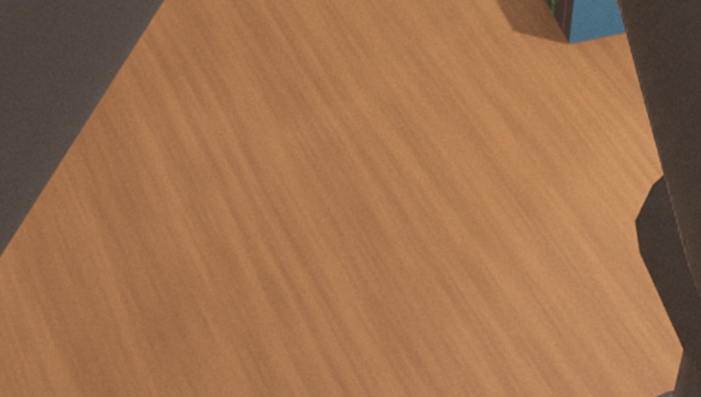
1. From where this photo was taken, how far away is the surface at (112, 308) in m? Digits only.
0.659
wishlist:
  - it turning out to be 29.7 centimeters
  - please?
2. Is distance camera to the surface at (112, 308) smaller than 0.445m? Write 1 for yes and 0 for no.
0
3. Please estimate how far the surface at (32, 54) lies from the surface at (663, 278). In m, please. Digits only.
0.298
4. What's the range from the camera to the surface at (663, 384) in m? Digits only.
0.625
